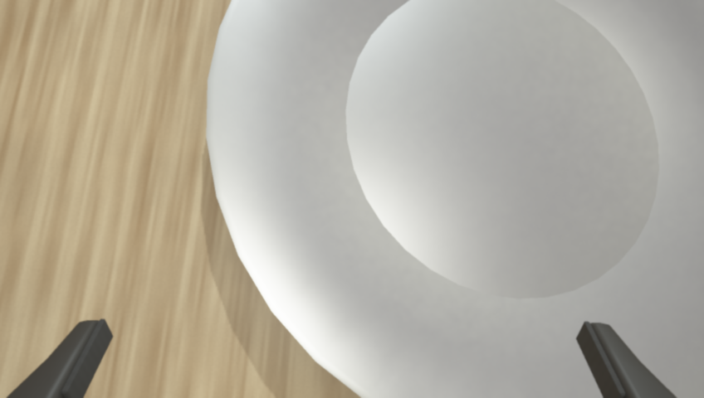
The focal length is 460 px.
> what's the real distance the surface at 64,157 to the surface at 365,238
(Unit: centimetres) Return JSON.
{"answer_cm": 12}
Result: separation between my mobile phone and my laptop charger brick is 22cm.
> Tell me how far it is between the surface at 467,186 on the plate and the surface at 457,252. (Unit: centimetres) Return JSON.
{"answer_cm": 3}
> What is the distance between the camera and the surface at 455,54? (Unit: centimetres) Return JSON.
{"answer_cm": 22}
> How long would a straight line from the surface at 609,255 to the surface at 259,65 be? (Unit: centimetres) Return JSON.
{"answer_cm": 17}
